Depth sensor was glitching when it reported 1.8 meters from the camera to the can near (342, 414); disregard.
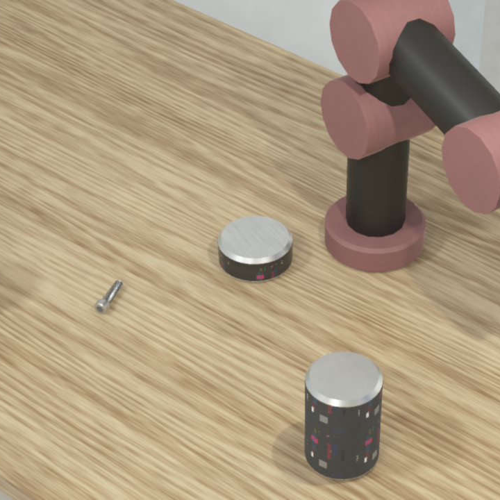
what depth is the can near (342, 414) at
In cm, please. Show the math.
True size ≈ 7.2 cm
Edge pixels: (305, 415), (380, 415)
Size in the image = 380 - 305 = 75 px
Focal length ≈ 1460 px
Depth = focal length × true size / size in the image = 1460 × 7.2 / 75 = 140.2 cm
